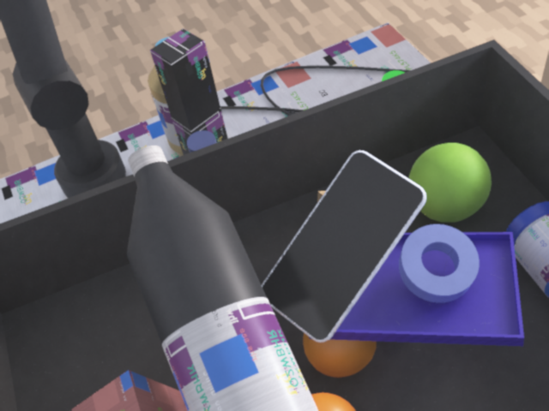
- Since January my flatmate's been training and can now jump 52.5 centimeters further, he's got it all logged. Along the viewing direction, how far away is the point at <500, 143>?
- 77.7 centimeters
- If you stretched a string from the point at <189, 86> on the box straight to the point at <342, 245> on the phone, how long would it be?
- 23.8 centimeters
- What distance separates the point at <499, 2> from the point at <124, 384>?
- 205.6 centimeters
